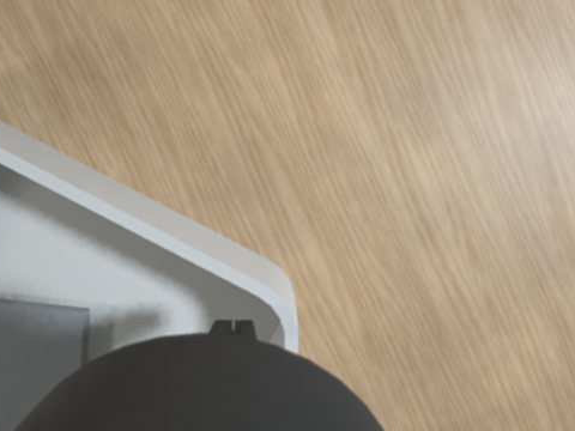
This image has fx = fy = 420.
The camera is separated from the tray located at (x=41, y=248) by 8 inches.
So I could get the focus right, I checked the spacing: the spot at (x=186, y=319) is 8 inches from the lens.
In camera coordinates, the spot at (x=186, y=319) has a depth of 8 inches.
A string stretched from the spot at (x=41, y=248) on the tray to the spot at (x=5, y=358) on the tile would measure 2 inches.
